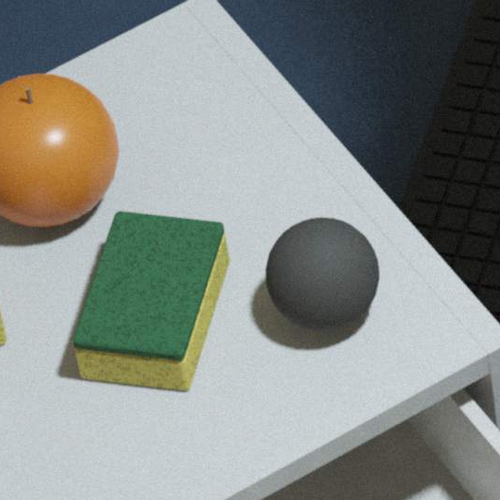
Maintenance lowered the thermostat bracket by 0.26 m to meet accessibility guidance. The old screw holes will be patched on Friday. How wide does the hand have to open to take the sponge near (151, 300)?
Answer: 0.06 m.
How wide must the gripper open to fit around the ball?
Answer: 0.06 m.
